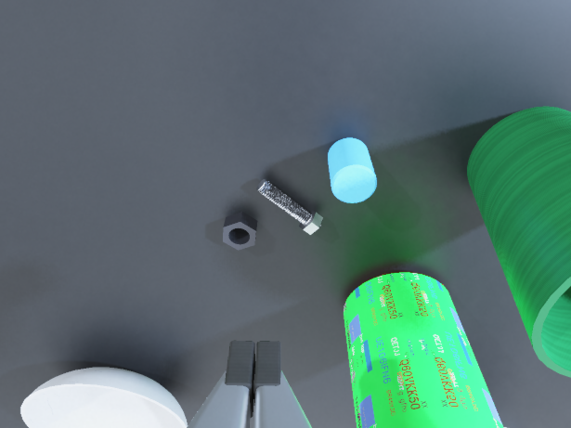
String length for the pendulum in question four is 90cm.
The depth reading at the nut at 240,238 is 23.9cm.
